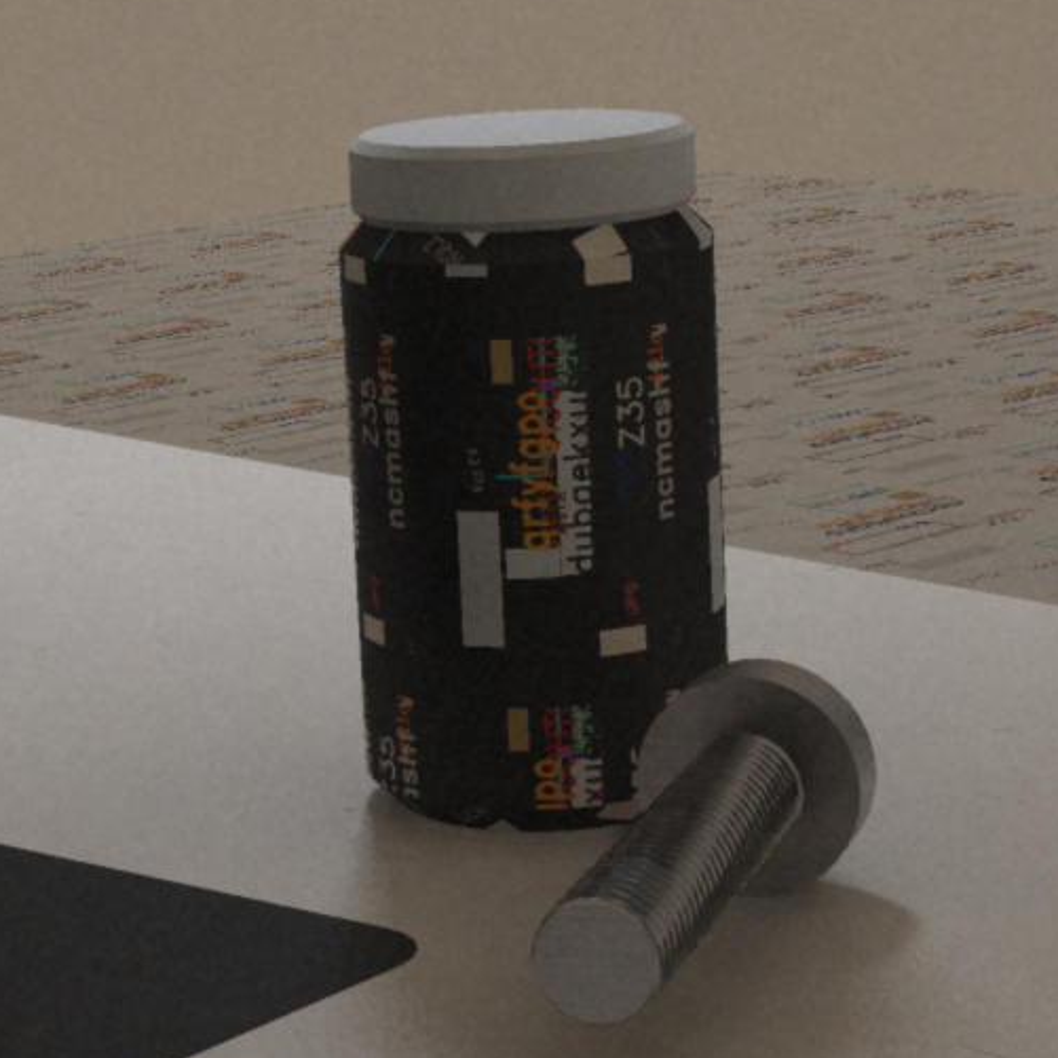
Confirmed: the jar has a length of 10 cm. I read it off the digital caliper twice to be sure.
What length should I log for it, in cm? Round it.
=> 10
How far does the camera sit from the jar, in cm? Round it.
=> 50
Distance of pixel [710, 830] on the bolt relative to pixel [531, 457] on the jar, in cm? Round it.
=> 7
